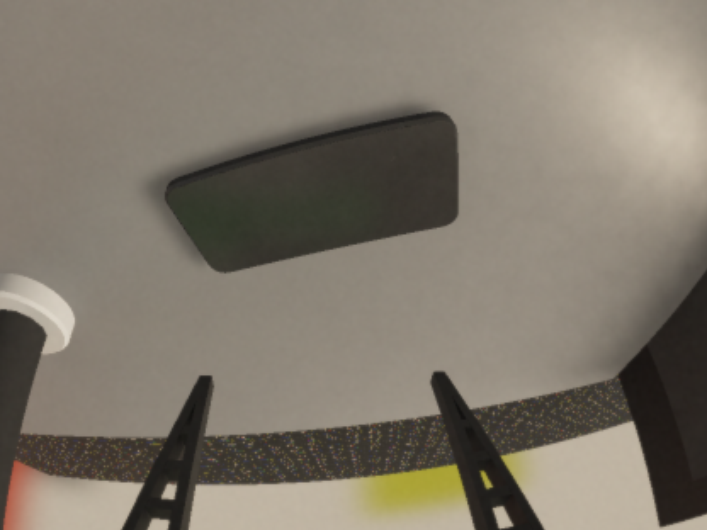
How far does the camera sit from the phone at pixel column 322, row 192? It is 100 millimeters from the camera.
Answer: 100 millimeters.
